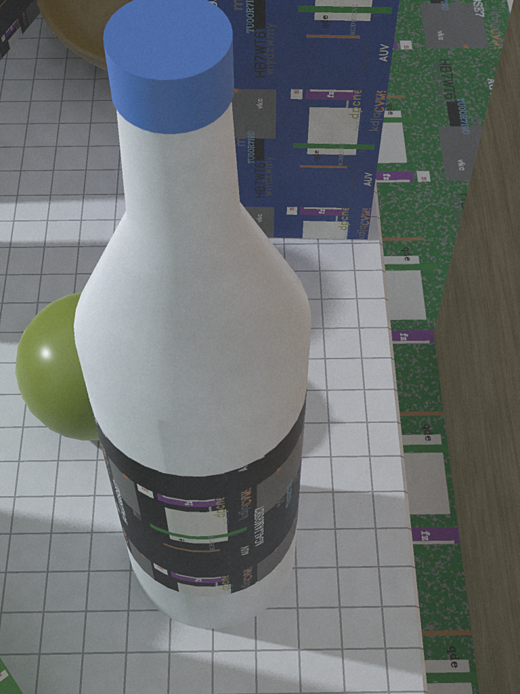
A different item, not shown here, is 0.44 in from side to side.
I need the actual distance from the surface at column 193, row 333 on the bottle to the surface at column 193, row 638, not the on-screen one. 8.5 in
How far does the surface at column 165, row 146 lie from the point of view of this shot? 10.3 in
